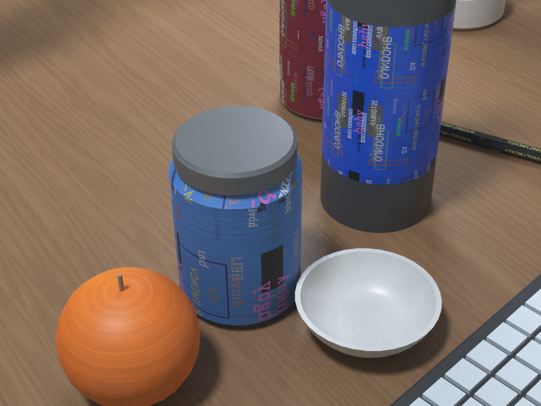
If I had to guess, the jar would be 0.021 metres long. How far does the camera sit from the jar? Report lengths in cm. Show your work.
True size ≈ 12.6 cm
Endpoints: (235, 106), (235, 325)
Size in the image = 325 − 106 = 219 px
Focal length ≈ 920 px
Depth = focal length × true size / size in the image = 920 × 12.6 / 219 = 52.9 cm
